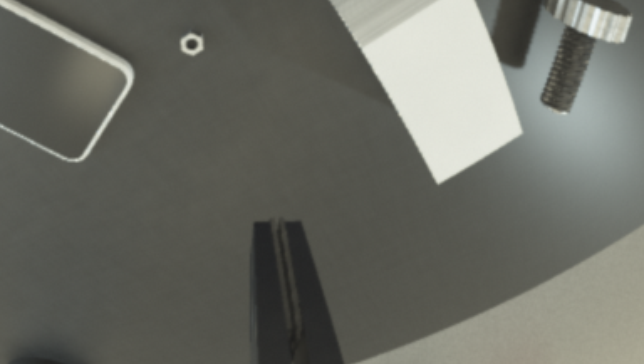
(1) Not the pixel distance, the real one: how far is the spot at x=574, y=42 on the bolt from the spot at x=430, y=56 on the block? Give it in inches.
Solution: I get 4.2 inches.
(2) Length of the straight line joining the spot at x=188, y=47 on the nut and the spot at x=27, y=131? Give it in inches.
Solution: approx 3.8 inches
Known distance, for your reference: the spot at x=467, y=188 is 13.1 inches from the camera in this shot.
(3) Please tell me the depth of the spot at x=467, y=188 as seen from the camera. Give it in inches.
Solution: The stated value is 13.1 inches.
